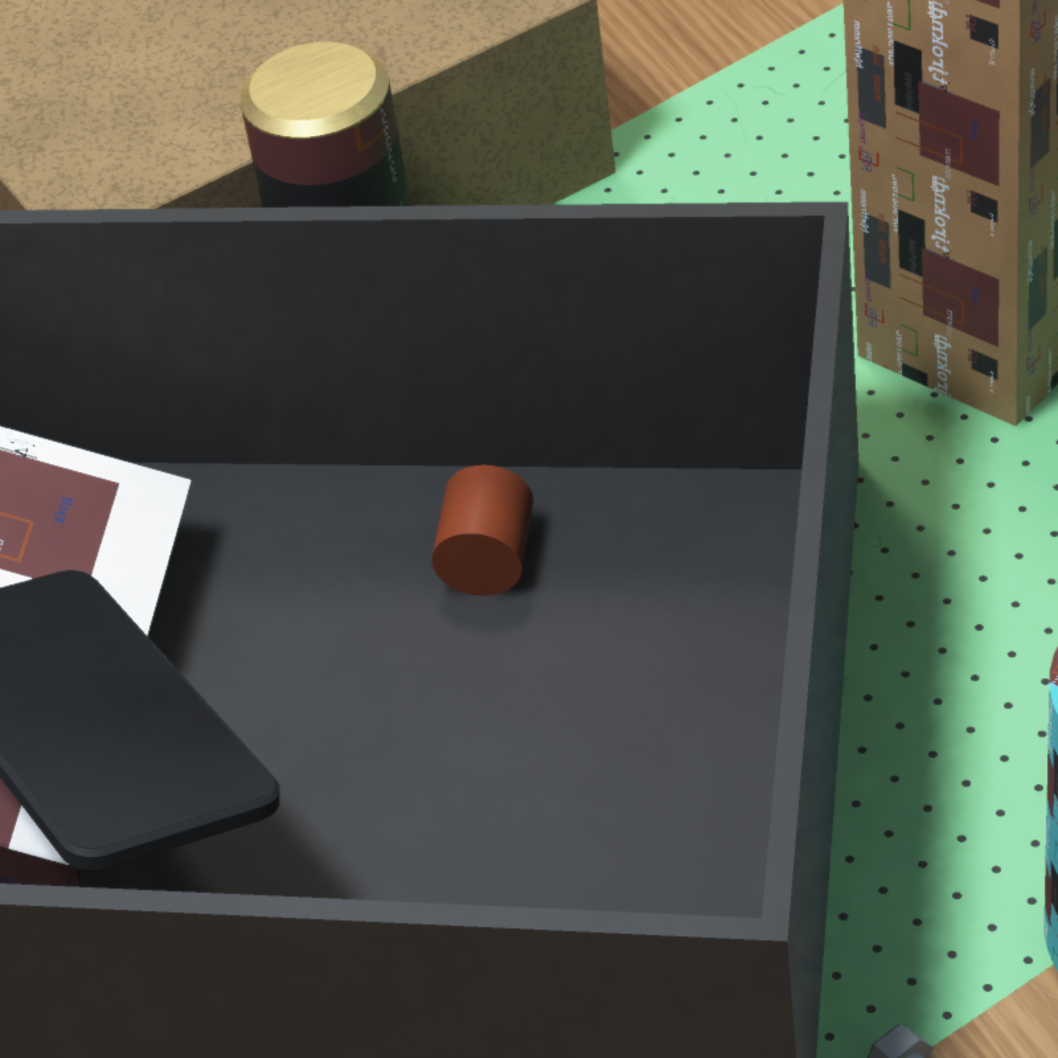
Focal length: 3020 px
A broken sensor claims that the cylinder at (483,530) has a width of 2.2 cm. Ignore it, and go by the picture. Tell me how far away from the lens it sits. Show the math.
True size ≈ 3.1 cm
Edge pixels: (439, 521), (527, 539)
Size in the image = √((527 - 439)² + (539 - 521)²) = 90 px
Distance from the camera = focal length · true size / size in the image = 3020 · 3.1 / 90 = 104.0 cm
